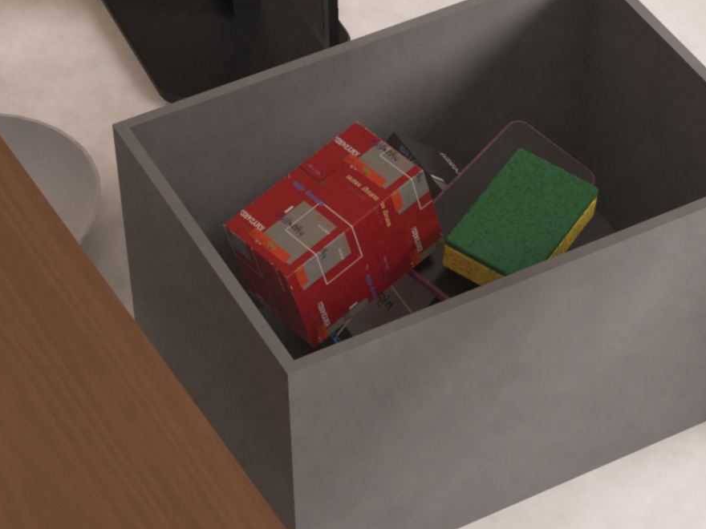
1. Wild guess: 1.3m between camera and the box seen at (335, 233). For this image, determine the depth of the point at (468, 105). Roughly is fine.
That's 1.7m.
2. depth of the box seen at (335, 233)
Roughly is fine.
It's roughly 1.5m from the lens.
